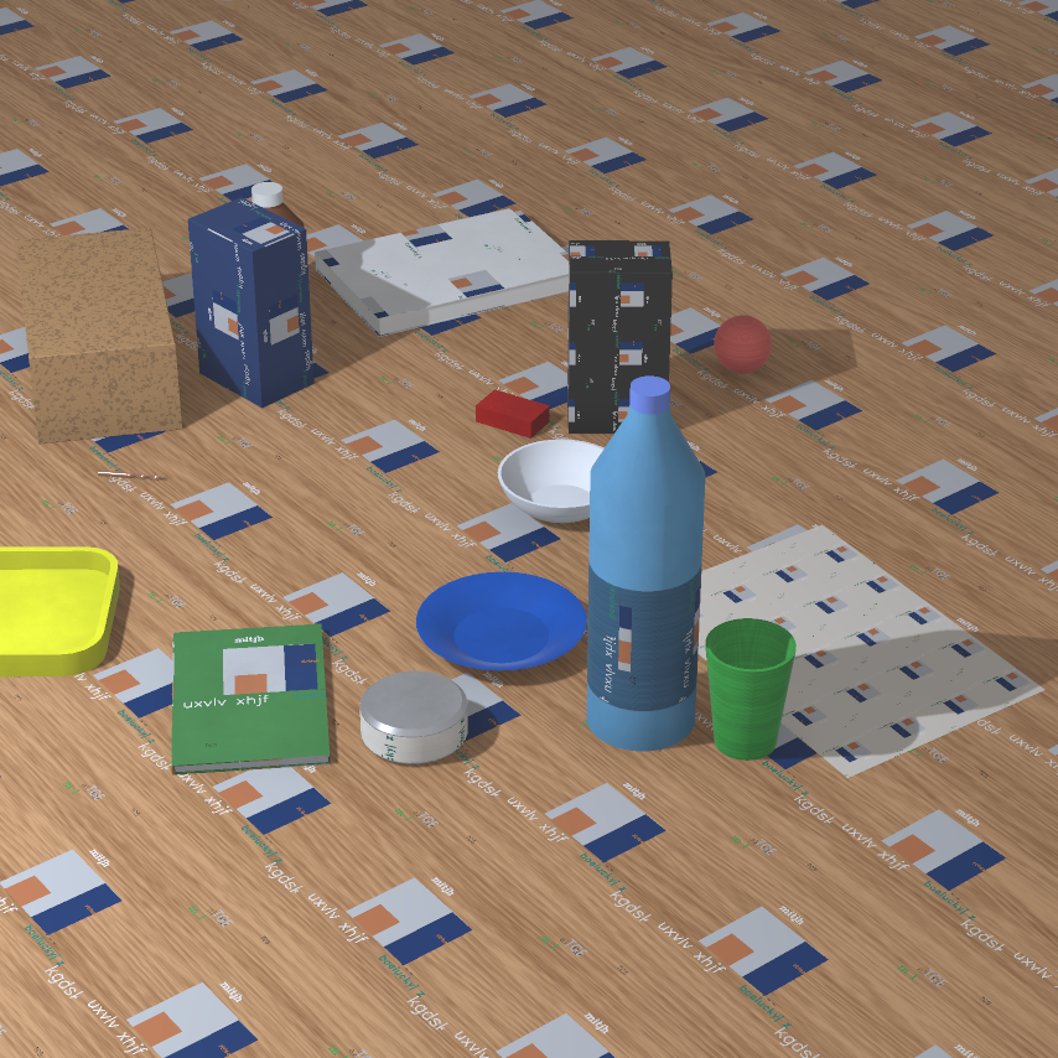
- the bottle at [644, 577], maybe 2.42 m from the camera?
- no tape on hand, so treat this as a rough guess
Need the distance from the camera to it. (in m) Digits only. 2.07
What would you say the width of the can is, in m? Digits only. 0.08
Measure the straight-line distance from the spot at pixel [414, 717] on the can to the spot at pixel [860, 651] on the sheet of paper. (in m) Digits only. 0.39
